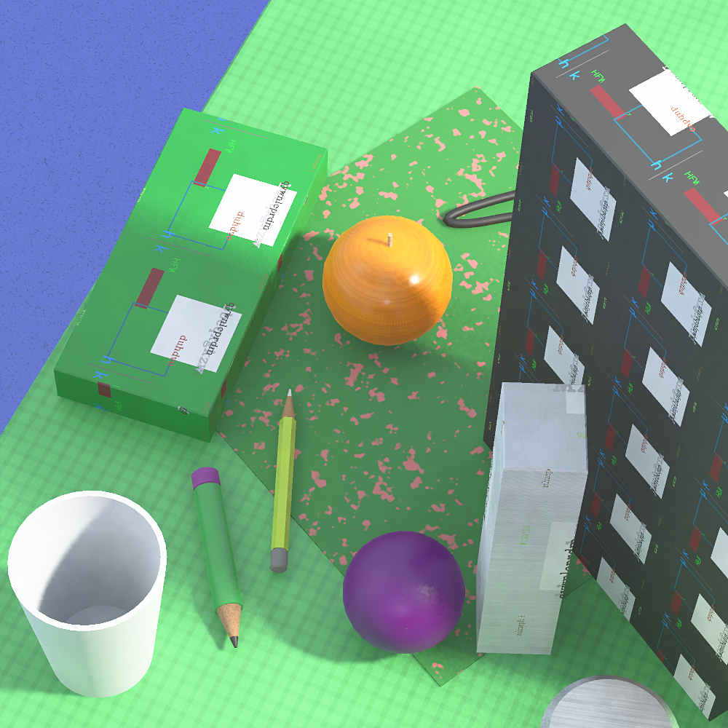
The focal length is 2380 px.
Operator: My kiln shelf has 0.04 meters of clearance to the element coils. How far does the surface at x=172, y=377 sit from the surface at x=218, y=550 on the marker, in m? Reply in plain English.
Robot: The surface at x=218, y=550 on the marker and the surface at x=172, y=377 are 0.1 meters apart.
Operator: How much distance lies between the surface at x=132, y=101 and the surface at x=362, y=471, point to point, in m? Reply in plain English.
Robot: A straight line from the surface at x=132, y=101 to the surface at x=362, y=471 would be 1.42 meters long.
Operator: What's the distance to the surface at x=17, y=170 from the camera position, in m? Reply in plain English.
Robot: The distance between the lens and the surface at x=17, y=170 is 2.61 meters.
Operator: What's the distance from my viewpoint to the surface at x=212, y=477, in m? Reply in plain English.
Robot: The scene depth at the surface at x=212, y=477 is 1.29 meters.
